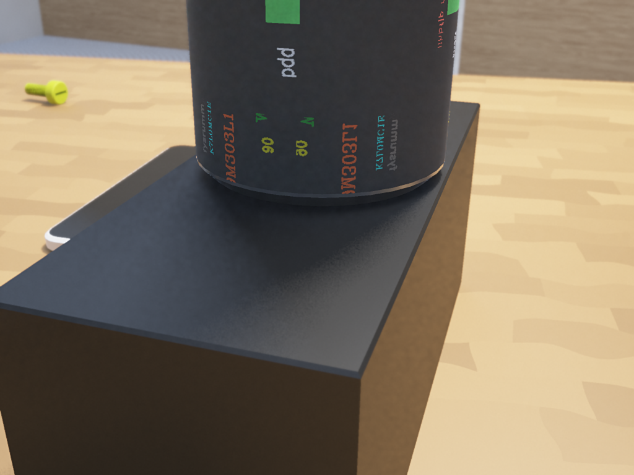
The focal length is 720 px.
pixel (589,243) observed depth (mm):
361
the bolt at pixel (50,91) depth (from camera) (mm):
583
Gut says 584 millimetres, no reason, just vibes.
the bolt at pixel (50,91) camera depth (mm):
583
